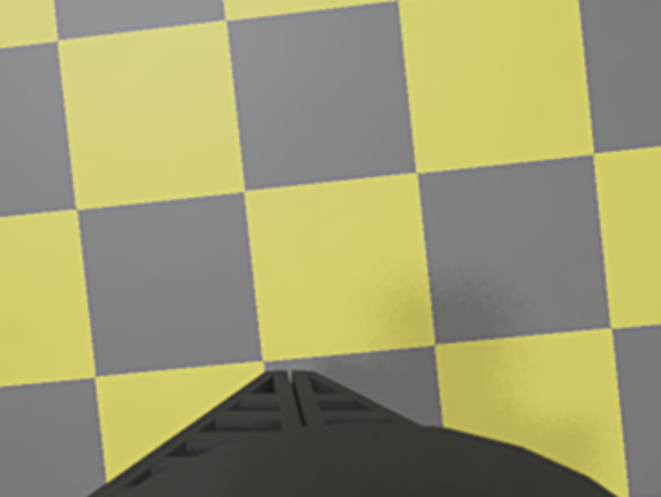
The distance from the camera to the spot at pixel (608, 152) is 23.1 cm.
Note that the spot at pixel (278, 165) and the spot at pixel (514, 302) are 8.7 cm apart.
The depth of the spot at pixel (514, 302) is 23.4 cm.
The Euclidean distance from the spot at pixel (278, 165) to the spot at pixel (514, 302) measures 8.7 cm.
